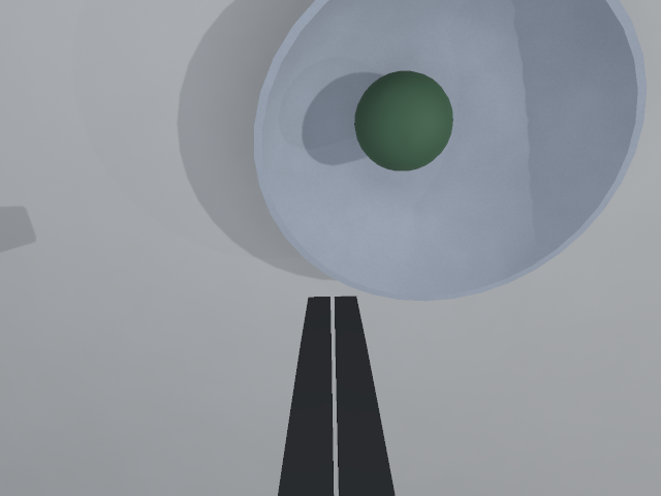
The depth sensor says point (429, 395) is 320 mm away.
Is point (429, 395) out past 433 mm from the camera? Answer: No
